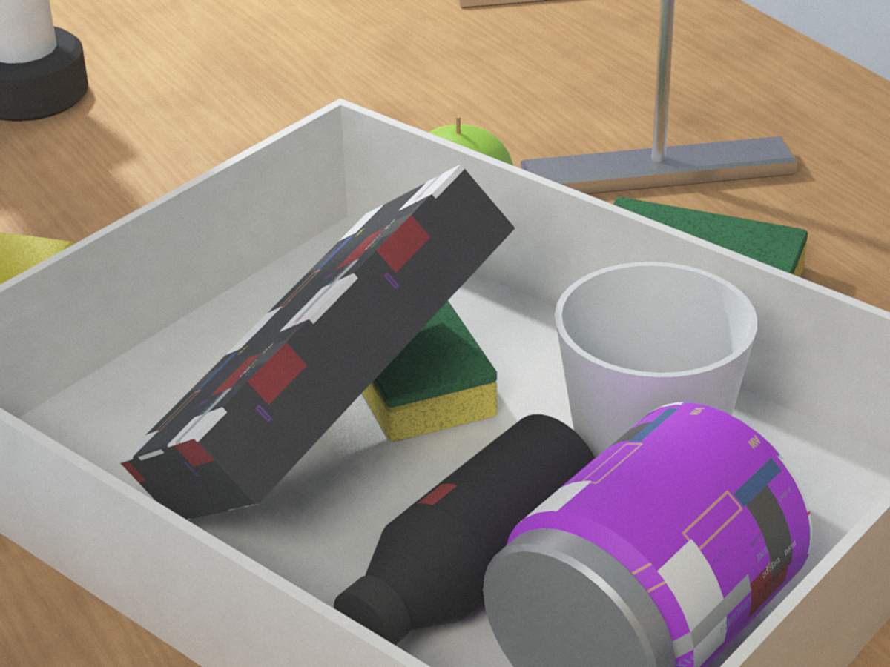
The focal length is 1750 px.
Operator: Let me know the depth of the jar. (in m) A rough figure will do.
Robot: 0.64m.
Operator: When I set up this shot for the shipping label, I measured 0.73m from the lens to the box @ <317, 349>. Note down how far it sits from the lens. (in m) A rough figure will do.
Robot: 0.73m.
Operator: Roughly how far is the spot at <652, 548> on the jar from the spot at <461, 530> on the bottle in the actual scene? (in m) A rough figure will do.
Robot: 0.1m.
